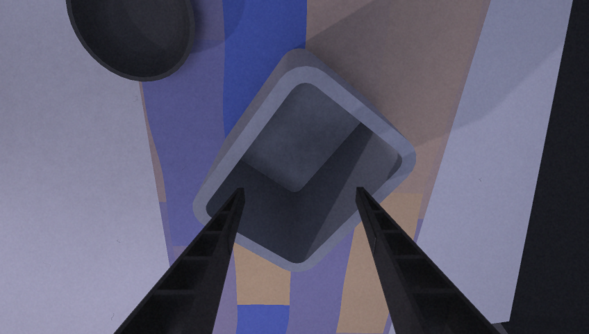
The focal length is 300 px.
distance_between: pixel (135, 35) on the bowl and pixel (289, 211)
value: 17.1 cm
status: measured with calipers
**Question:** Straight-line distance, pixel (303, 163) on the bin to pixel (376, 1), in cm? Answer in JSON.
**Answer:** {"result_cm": 13.3}

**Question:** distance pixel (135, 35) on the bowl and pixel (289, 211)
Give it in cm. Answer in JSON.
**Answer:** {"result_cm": 17.1}

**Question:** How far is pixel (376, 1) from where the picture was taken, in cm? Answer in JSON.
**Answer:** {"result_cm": 20.8}

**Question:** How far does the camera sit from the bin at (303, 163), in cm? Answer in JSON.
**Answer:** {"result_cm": 25.9}

